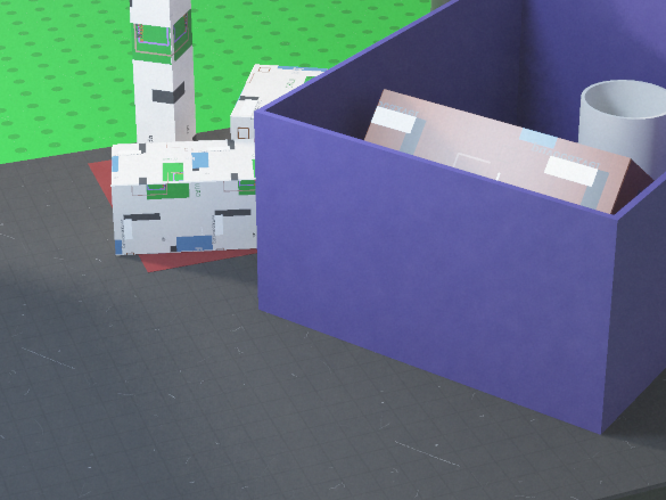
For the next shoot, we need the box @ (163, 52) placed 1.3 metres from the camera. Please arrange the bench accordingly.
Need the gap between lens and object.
1.5 metres

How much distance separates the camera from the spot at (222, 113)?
3.29 metres

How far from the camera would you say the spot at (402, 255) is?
1.29 metres

